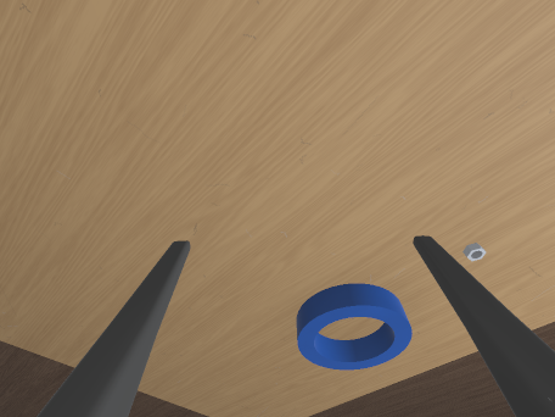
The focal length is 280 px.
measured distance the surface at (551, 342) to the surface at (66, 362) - 285 cm.
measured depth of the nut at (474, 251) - 22 cm.
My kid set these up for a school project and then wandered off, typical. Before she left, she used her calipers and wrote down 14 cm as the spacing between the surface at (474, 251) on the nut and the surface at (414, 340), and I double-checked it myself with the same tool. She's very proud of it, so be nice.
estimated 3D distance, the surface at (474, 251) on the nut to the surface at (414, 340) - 14 cm.
